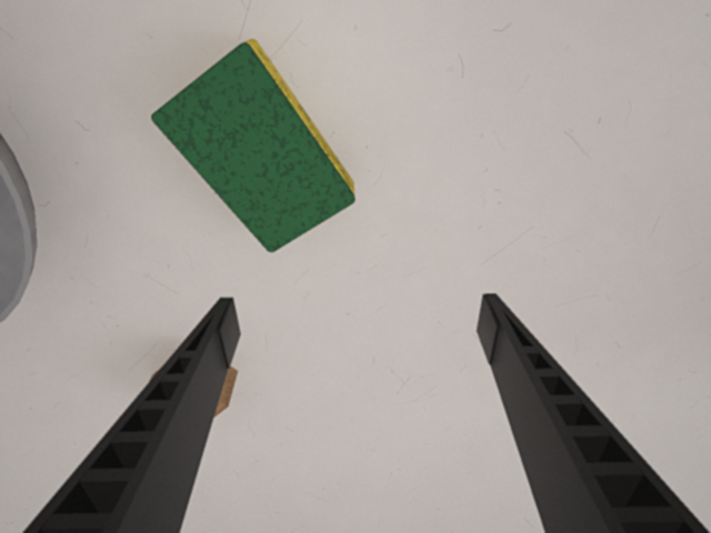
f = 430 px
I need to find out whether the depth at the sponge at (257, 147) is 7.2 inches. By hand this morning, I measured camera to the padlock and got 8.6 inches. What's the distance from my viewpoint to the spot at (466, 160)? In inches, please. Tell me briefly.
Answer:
Somewhere near 9.2 inches.
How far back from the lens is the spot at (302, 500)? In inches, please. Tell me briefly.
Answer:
Depth: 15.9 inches.
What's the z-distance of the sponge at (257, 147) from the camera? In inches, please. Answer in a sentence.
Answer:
It's 7.9 inches away.
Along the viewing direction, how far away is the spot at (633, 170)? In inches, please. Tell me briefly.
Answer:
Depth: 9.4 inches.
